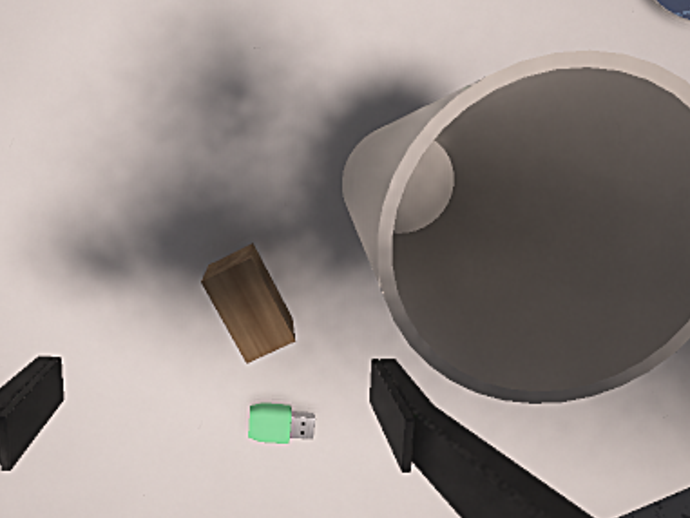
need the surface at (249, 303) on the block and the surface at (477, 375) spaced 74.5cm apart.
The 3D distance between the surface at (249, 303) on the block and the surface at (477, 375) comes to 10.2cm.
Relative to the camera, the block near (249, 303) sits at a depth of 18.1cm.
